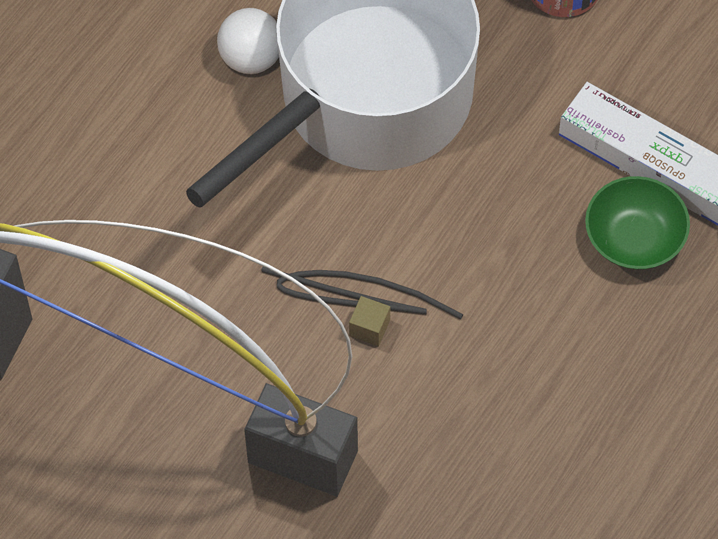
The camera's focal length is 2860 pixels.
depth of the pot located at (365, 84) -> 2.91m.
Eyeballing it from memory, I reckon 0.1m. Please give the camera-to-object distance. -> The camera is 2.91m from the pot located at (365, 84).
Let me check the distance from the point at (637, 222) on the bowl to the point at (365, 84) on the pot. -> Approximately 0.31m.
